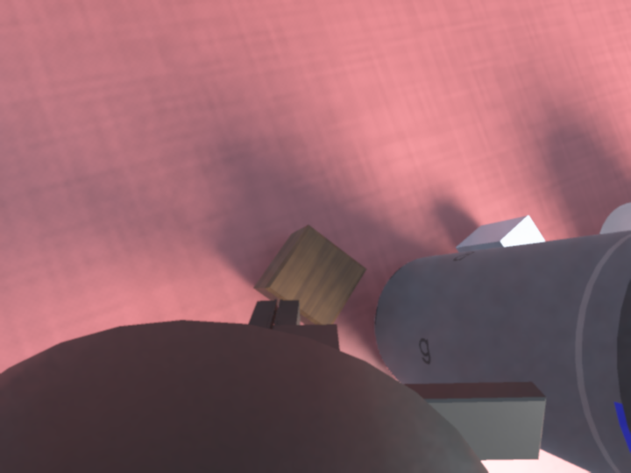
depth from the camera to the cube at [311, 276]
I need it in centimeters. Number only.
14.8

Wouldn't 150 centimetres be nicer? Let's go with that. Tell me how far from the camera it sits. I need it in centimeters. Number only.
14.8

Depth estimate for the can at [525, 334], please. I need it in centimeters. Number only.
10

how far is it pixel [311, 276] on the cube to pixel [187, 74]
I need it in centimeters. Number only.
10.6

